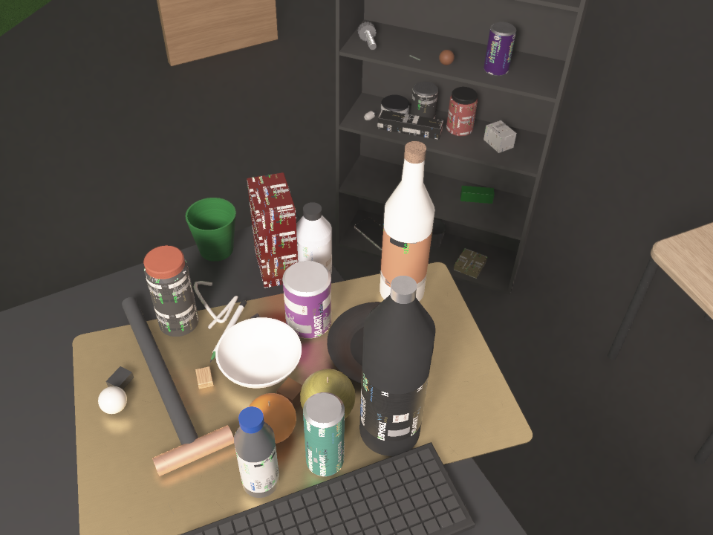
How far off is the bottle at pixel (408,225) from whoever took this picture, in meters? Approximately 1.097 m
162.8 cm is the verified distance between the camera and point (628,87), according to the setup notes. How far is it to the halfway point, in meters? 0.814 m
